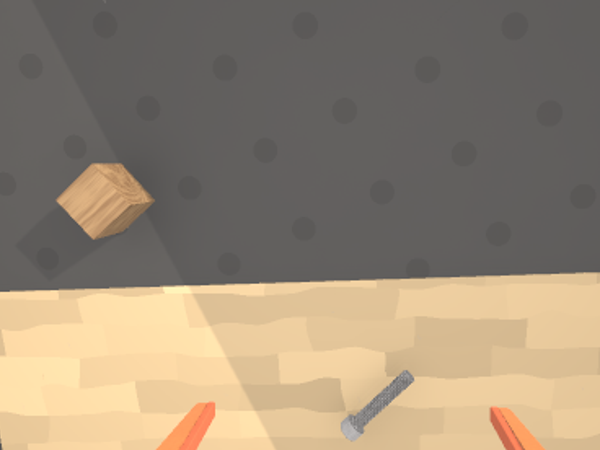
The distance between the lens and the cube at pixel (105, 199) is 8.5 in.
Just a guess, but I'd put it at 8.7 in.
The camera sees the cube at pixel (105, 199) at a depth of 8.5 in.
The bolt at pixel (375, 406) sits 9 in from the camera.
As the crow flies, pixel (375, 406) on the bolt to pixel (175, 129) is 7.4 in.
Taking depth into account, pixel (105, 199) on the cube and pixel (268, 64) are 4.2 in apart.
